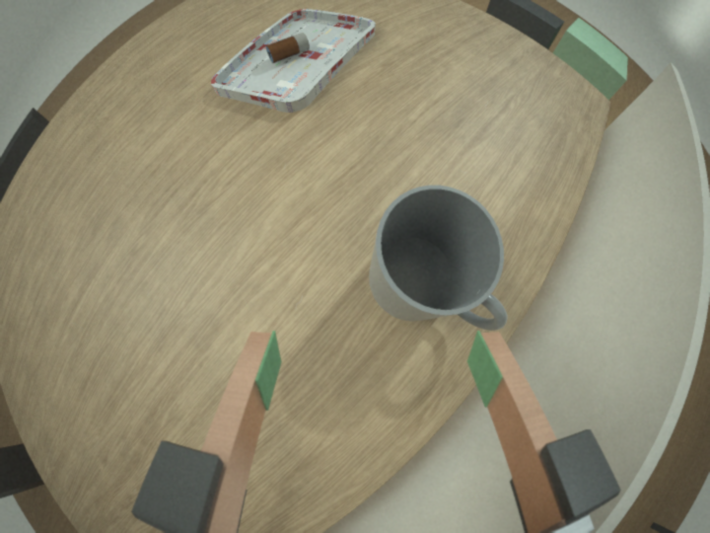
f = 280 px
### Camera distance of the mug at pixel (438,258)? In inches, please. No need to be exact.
11 inches

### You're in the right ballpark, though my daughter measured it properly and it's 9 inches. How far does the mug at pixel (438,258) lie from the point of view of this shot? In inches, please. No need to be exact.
9 inches

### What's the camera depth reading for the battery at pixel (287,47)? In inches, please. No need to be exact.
11 inches

